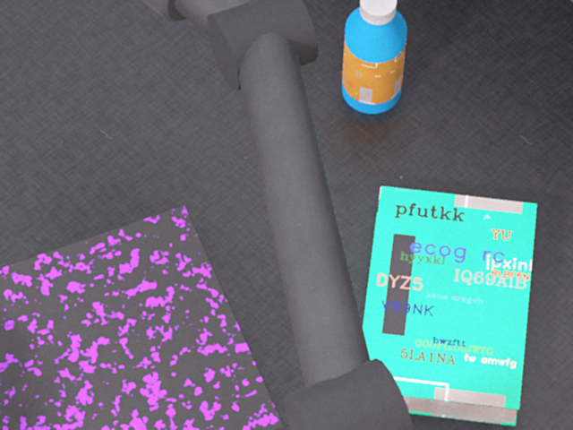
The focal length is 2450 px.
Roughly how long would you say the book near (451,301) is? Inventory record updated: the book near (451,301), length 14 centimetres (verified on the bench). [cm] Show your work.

Real size ≈ 14.0 cm, as given
No estimate is needed, so the answer is 14.0 cm.
